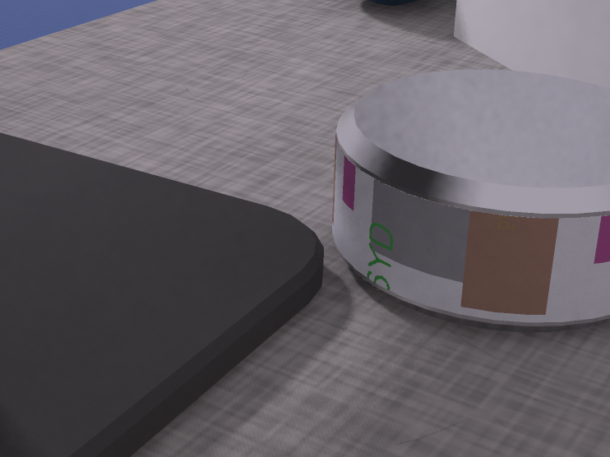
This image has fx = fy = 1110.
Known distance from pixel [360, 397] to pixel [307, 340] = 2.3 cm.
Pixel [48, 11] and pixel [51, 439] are 354.5 cm apart.
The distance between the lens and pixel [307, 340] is 23.7 cm.
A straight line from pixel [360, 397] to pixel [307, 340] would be 2.3 cm long.
